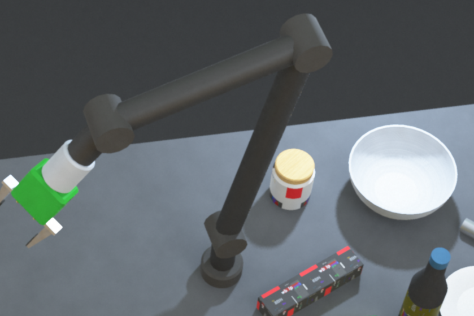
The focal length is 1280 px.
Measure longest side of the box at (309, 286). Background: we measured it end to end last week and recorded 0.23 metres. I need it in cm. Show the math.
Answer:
Actual size = 23.0 cm, as given
Answer: 23.0 cm
